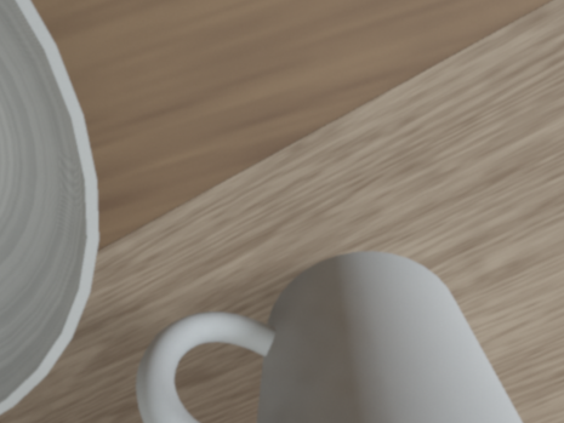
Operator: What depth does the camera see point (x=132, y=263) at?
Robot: 19.6 cm
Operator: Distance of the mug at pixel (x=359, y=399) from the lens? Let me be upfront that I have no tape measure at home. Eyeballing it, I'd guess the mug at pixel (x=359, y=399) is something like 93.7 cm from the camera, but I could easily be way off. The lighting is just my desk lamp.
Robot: 11.8 cm
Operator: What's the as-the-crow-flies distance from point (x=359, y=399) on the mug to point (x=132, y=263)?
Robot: 10.9 cm
